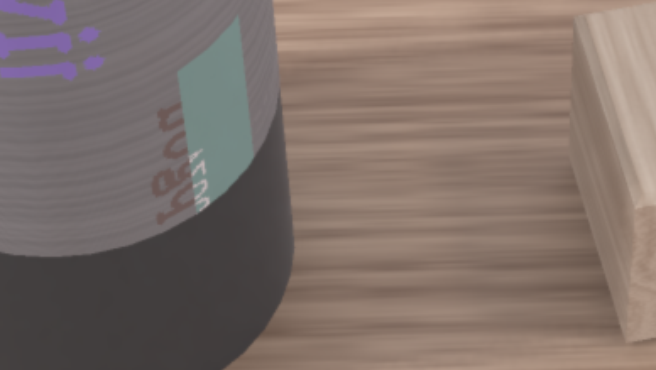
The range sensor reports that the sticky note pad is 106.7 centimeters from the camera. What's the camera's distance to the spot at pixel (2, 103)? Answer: ~35.7 centimeters
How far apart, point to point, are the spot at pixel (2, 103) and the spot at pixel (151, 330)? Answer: ~5.6 centimeters
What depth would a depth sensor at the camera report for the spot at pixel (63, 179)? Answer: ~37 centimeters
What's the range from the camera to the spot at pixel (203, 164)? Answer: ~38 centimeters
